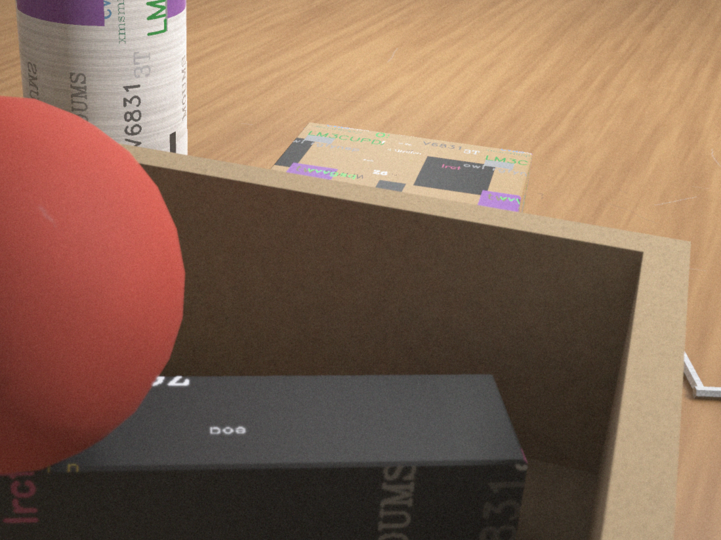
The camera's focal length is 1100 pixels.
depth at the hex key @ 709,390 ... 36.3 cm.
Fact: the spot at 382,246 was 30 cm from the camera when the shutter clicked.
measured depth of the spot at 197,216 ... 31.3 cm.
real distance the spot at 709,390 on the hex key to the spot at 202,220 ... 17 cm.
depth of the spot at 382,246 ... 30 cm.
